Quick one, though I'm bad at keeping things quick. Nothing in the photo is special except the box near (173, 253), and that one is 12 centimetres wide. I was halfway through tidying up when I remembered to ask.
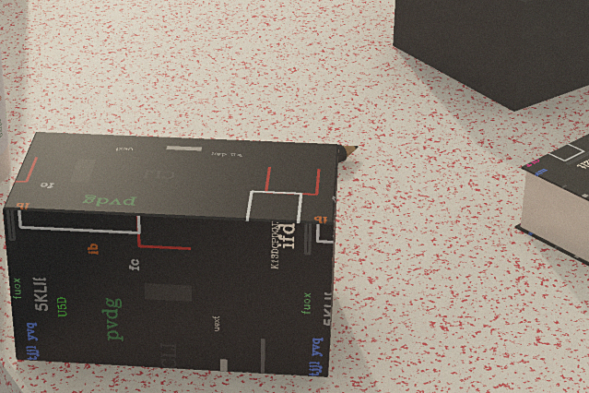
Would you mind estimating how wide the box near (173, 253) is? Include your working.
Real size ≈ 12.0 cm (as stated)
There's nothing to calculate: the width is 12.0 cm.
